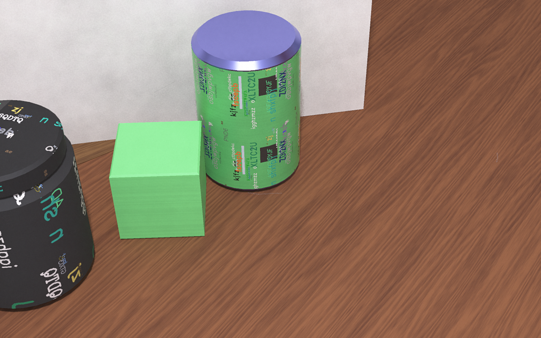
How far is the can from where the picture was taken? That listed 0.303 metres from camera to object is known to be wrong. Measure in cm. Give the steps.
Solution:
Real span ≈ 12.6 cm
Edge pixels: (246, 10), (246, 190)
Apparent span = 190 - 10 = 180 px
Focal length ≈ 810 px
Distance = focal length × real span / apparent span = 810 × 12.6 / 180 = 56.7 cm
